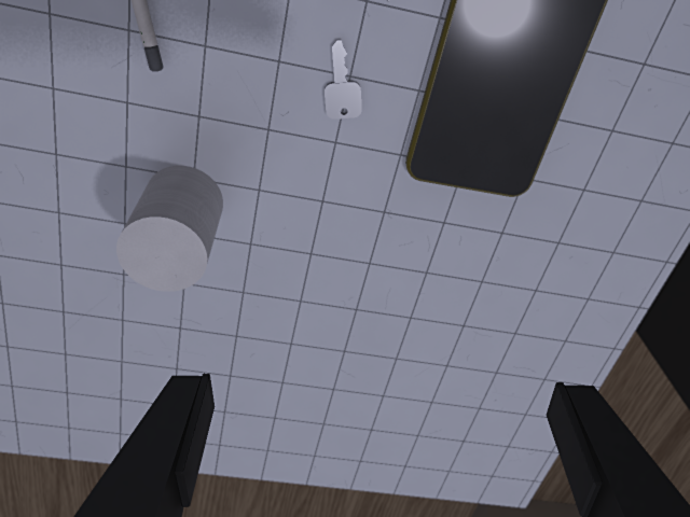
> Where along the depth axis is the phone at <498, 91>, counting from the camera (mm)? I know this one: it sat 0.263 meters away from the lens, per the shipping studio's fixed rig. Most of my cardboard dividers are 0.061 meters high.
263mm
